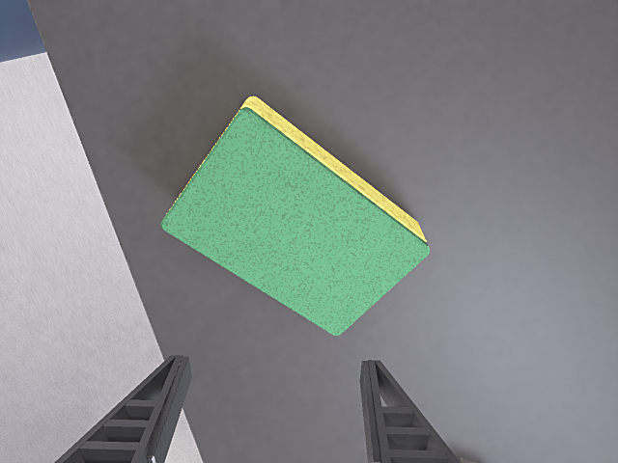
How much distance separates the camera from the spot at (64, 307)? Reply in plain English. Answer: About 47.5 inches.
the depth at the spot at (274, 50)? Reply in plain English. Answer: About 7 inches from the camera.
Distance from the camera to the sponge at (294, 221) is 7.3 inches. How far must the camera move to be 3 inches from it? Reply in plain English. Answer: It works out to 4.3 inches.
